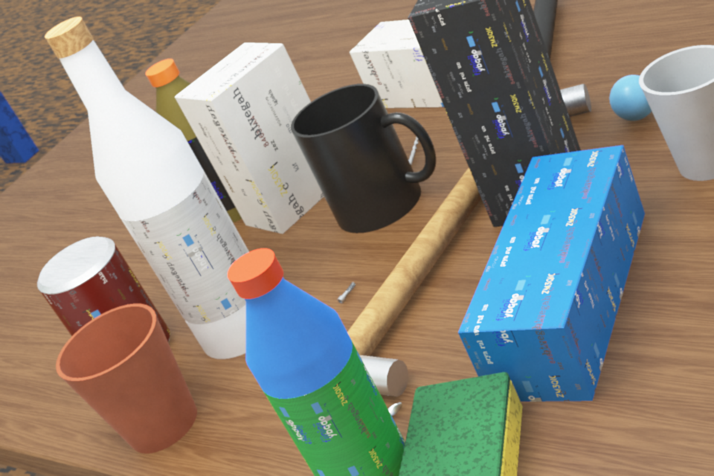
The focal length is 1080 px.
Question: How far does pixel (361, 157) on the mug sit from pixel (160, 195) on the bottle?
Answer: around 19.9 cm

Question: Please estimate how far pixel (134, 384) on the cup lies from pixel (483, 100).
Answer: around 34.3 cm

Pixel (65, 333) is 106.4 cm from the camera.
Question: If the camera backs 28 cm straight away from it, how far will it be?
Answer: 134.4 cm

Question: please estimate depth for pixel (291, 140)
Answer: around 104.1 cm

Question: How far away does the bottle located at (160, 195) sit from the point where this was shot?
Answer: around 83 cm

